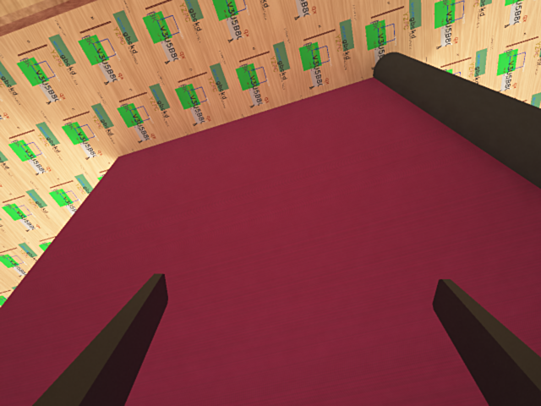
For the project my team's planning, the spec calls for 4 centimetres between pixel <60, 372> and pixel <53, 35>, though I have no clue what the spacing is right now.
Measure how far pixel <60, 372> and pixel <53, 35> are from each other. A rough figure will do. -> ~73 centimetres
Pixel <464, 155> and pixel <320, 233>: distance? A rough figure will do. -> ~24 centimetres
